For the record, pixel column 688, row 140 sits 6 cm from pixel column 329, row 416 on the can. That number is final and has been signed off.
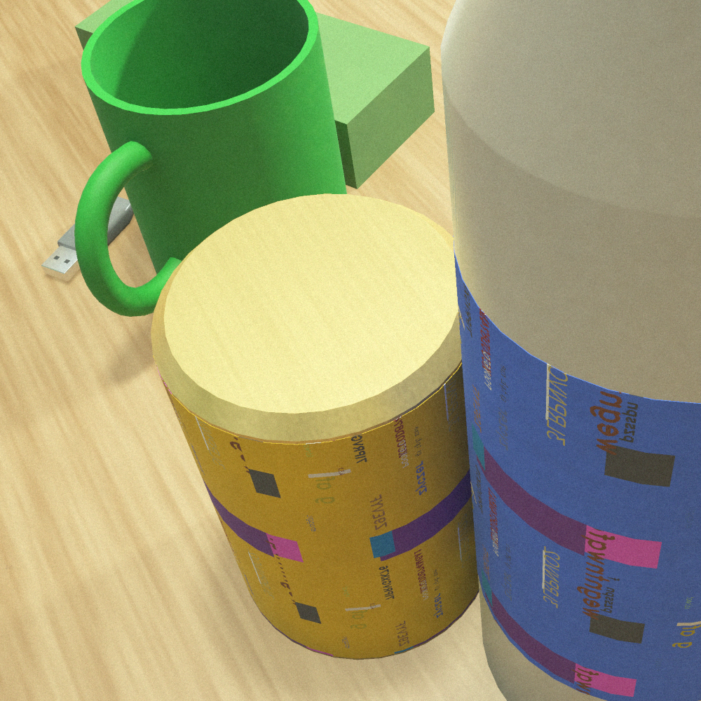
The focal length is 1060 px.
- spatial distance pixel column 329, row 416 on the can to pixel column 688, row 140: 6 cm
